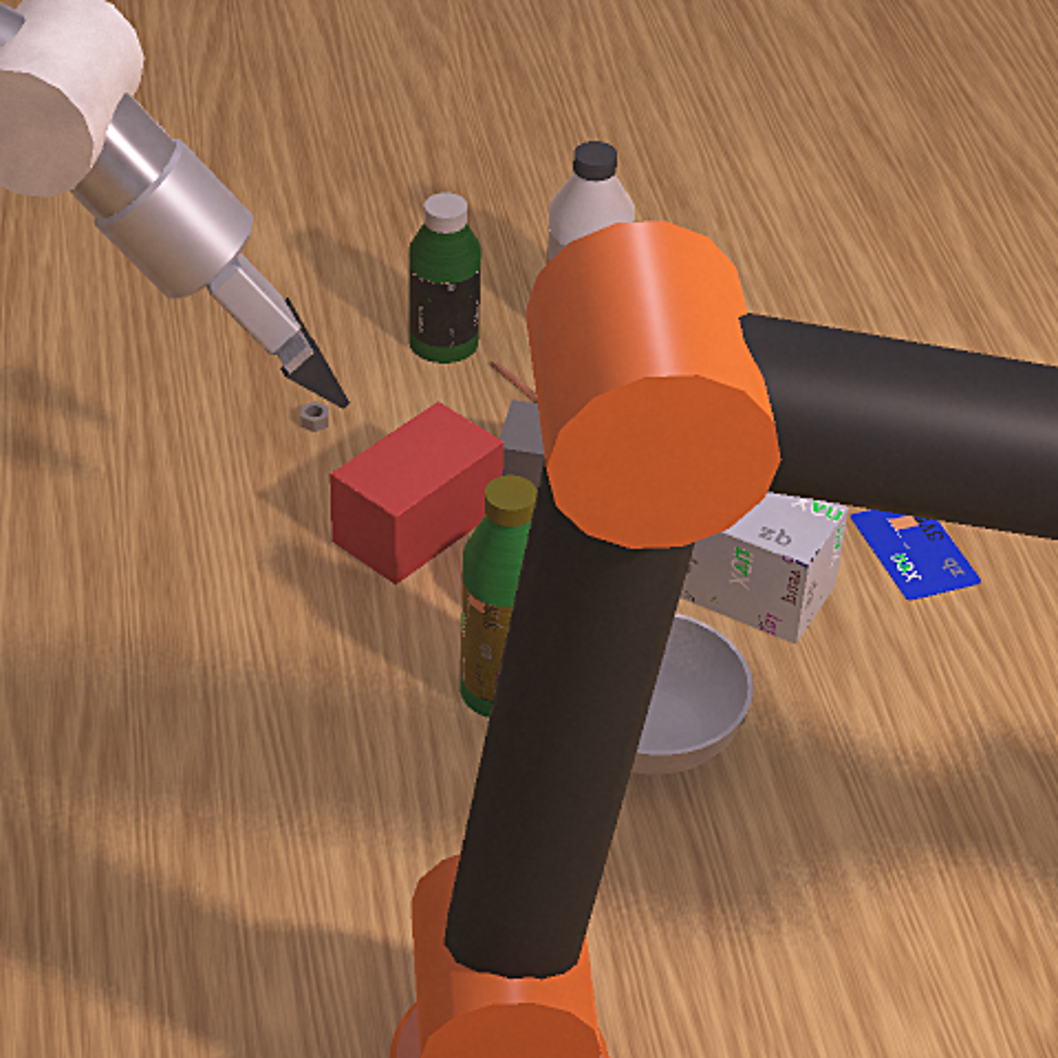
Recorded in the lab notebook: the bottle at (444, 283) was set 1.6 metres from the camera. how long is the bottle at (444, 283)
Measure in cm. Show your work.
Depth = 160.0 cm (as stated)
Endpoints: (445, 192), (445, 362)
Span in the image = 362 - 192 = 170 px
Focal length ≈ 2360 px
Actual span = depth * span in the image / focal length = 160.0 * 170 / 2360 = 11.5 cm
